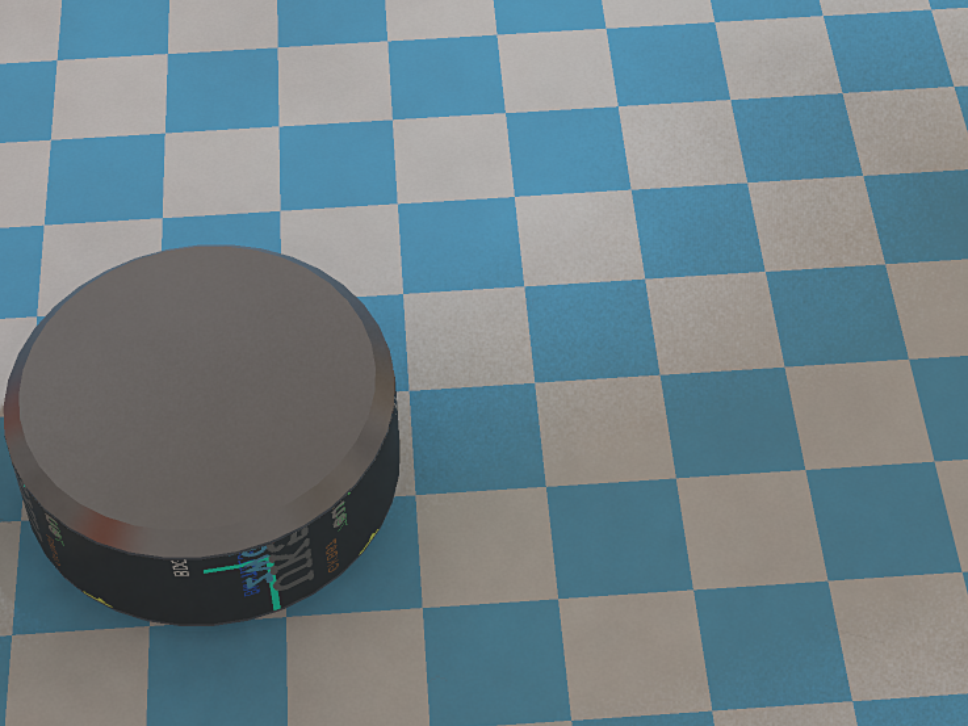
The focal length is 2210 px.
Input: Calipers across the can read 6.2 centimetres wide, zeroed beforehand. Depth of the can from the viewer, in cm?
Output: 35.3 centimetres.
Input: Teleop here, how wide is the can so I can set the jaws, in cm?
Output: 6.2 centimetres.
